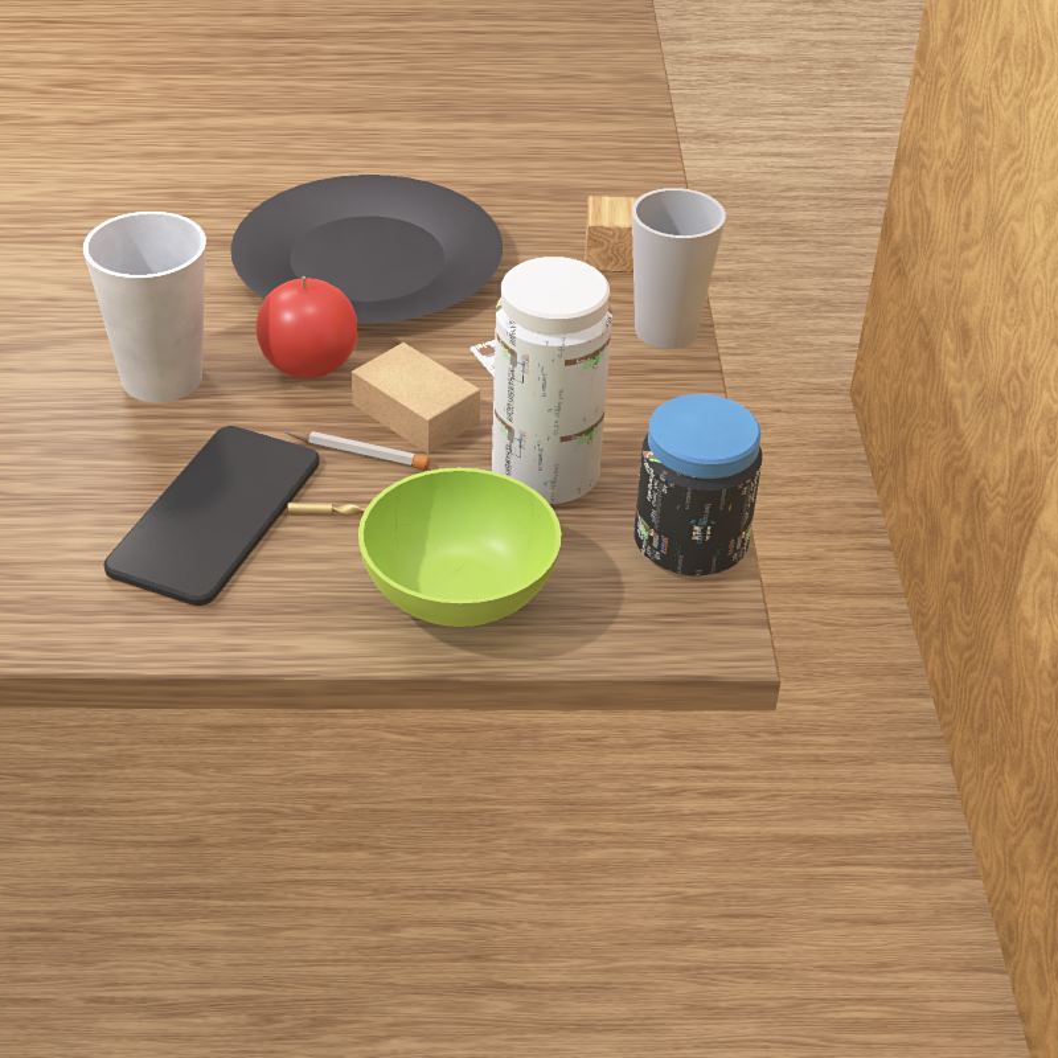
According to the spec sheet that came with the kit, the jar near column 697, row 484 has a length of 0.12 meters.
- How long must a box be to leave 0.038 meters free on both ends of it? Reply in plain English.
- That comes to 0.196 meters.
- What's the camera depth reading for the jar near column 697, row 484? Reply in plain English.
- 1.14 meters.
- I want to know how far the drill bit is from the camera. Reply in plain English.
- The camera is 1.234 meters from the drill bit.
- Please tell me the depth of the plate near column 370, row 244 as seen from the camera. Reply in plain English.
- Depth: 1.489 meters.
